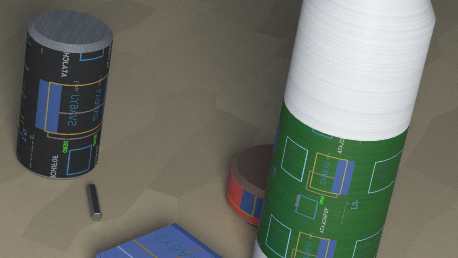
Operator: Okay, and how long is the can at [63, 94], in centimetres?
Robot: Roughly 13.4 cm
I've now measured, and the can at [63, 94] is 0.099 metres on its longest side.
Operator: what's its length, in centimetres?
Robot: 9.9 cm
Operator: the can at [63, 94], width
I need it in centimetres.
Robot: Roughly 4.8 cm
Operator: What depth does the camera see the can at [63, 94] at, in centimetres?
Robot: Roughly 79.5 cm
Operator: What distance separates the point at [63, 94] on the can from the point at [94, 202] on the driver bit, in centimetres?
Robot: Roughly 6.4 cm
